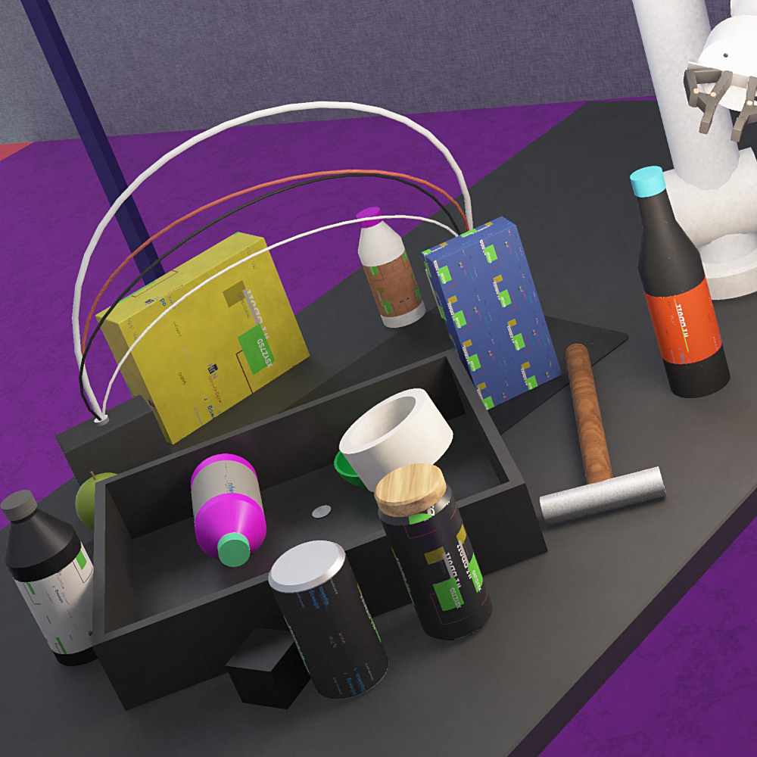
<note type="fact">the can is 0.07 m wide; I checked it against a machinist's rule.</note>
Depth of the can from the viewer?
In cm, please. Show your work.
Physical size = 7.0 cm (your figure)
Edge pixels: (292, 635), (365, 605)
Size in the image = √((365 − 292)² + (635 − 605)²) = 79 px
Focal length ≈ 1500 px
Distance from the camera = focal length × physical size ÷ size in the image = 1500 × 7.0 ÷ 79 = 132.9 cm
